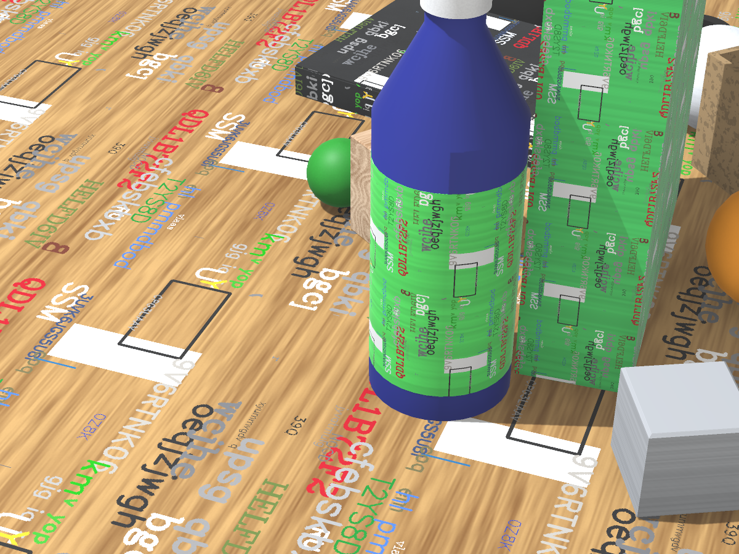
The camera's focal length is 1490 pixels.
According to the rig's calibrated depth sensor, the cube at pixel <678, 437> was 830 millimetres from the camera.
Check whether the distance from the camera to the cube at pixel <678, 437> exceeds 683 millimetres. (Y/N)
Y
